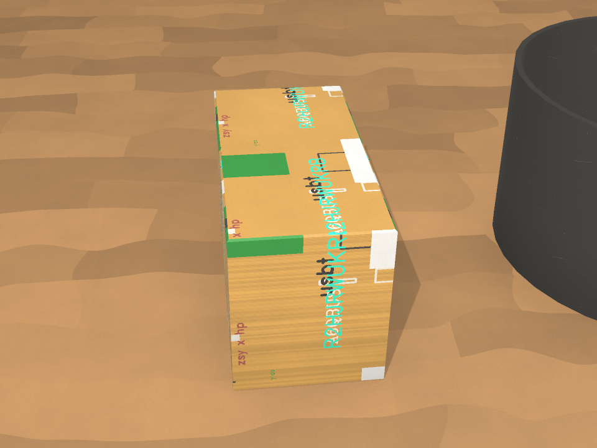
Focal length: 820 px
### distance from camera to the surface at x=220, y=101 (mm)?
401 mm

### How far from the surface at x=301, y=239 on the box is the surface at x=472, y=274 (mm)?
141 mm

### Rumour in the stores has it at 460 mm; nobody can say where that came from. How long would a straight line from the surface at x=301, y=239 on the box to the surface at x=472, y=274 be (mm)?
141 mm

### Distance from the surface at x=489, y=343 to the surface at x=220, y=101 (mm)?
171 mm

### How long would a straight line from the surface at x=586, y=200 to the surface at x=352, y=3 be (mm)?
448 mm

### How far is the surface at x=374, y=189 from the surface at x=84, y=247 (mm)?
175 mm

